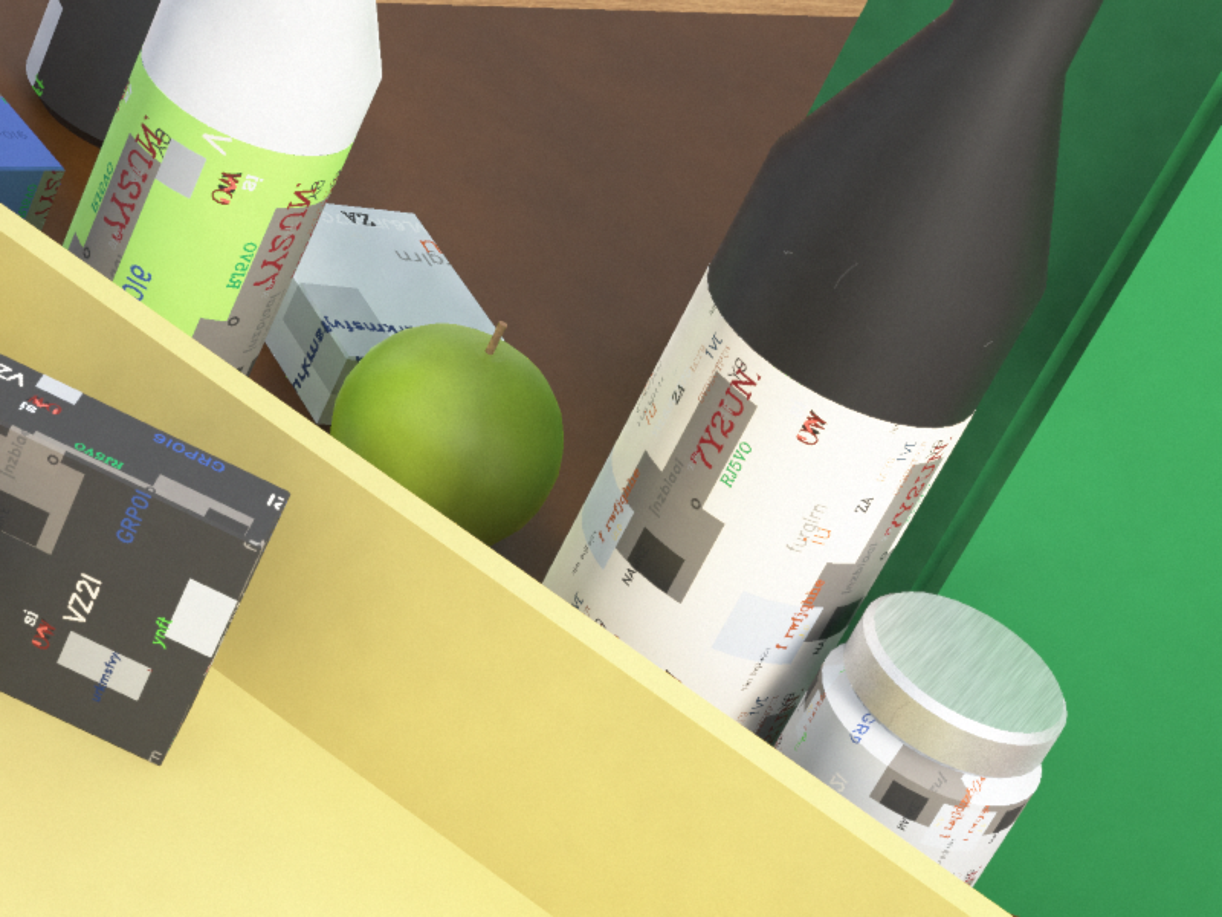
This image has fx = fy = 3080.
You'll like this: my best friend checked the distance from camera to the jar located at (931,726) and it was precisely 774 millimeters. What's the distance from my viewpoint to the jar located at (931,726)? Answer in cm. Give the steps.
Distance: about 77.4 cm (from the question)
No estimate is needed, so the answer is 77.4 cm.
